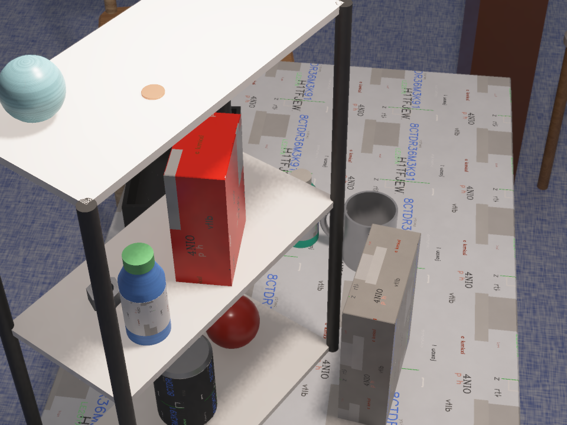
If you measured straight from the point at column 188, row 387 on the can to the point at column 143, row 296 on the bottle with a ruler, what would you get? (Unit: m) 0.259 m or so.
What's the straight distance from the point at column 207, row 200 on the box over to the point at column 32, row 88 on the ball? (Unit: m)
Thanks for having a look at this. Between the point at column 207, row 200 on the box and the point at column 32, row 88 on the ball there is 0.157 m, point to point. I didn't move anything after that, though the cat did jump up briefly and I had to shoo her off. It's 0.157 m.
